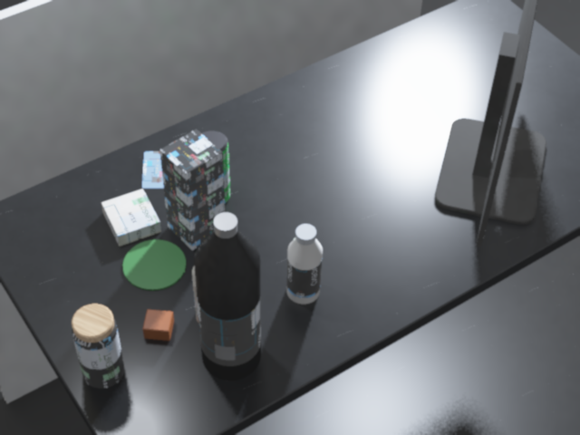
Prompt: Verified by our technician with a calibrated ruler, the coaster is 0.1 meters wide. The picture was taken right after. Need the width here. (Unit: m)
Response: 0.1

